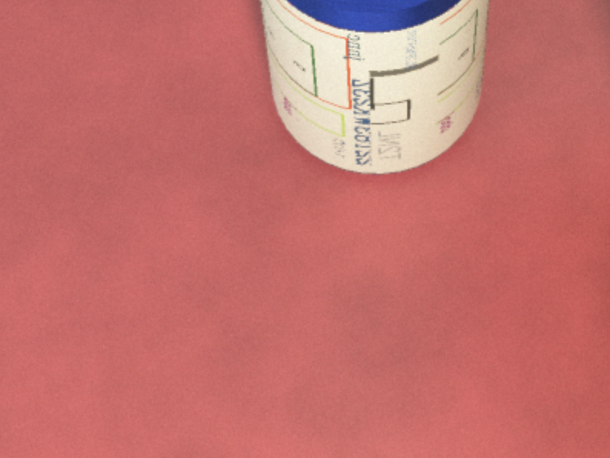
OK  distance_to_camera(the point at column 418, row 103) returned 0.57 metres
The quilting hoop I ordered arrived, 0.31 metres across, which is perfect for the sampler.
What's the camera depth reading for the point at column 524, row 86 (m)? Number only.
0.626
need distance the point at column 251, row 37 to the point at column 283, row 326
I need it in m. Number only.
0.103
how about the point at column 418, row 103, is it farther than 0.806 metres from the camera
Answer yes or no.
No.
